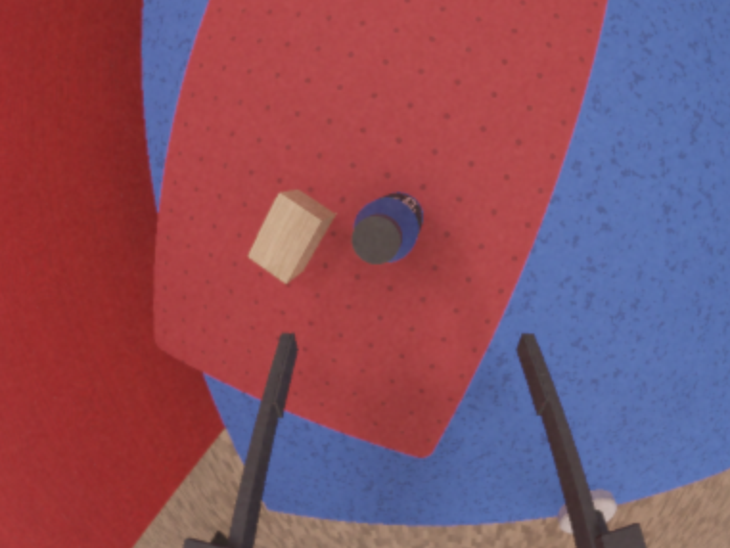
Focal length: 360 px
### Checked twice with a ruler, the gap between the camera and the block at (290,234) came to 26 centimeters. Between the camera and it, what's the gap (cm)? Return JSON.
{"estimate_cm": 26}

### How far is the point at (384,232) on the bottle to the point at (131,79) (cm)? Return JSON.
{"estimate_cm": 58.9}

